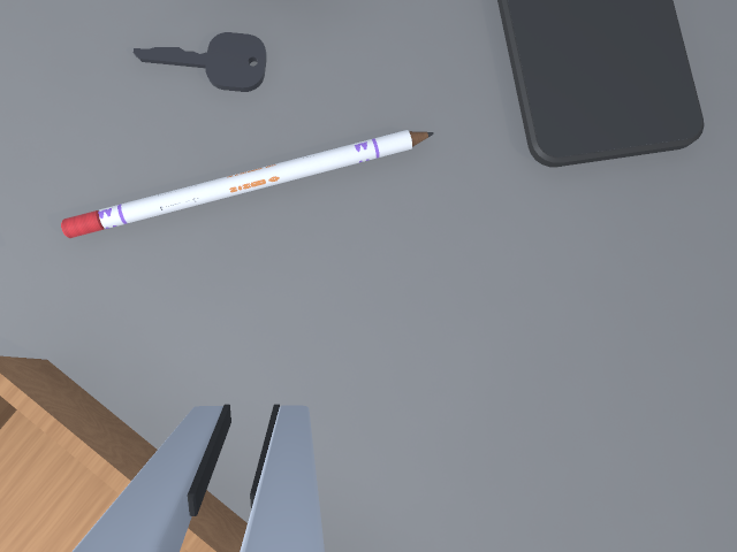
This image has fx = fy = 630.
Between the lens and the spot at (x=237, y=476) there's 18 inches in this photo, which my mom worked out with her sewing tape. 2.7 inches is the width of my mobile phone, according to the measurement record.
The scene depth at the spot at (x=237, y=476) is 18 inches.
